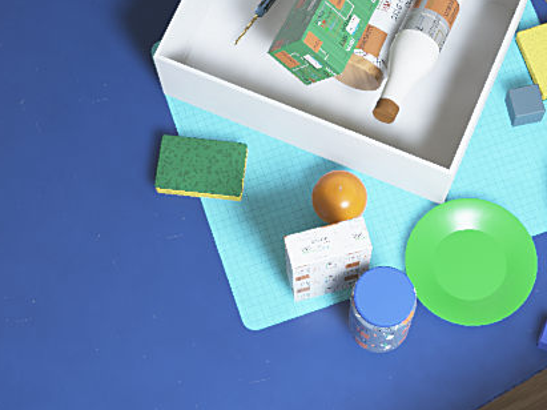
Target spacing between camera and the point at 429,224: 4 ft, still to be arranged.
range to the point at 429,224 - 5.5 ft
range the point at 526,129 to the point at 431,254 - 0.7 ft
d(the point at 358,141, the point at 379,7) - 0.6 ft
